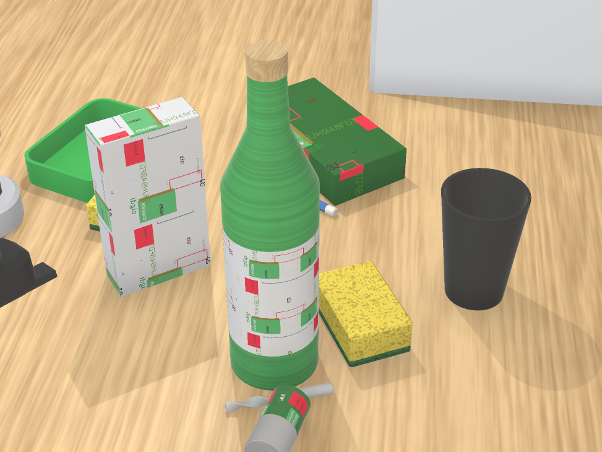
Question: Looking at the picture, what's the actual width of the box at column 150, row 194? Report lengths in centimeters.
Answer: approximately 9.8 cm

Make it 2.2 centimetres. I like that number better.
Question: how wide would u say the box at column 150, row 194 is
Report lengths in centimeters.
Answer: approximately 9.8 cm

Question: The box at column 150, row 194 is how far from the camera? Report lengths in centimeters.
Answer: approximately 93.5 cm

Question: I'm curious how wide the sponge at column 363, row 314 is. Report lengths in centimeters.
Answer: approximately 6.5 cm

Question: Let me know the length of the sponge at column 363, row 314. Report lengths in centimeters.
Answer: approximately 9.2 cm

